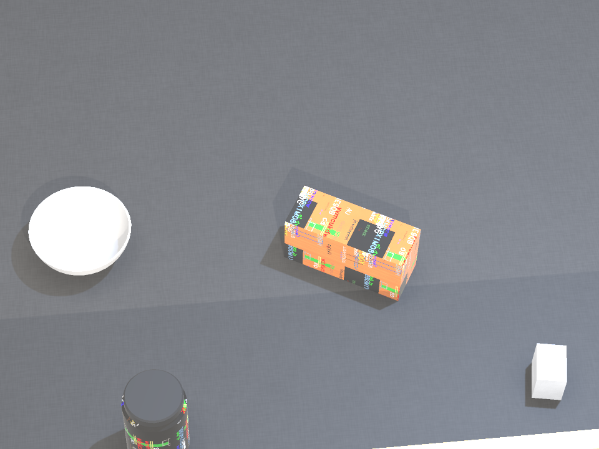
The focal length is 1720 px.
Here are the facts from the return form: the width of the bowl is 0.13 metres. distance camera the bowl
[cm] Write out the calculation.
True size ≈ 13.0 cm (your figure)
Opposite edges: (29, 231), (130, 231)
Size in the image = 130 − 29 = 101 px
Distance = focal length × true size ÷ size in the image = 1720 × 13.0 ÷ 101 = 221.4 cm
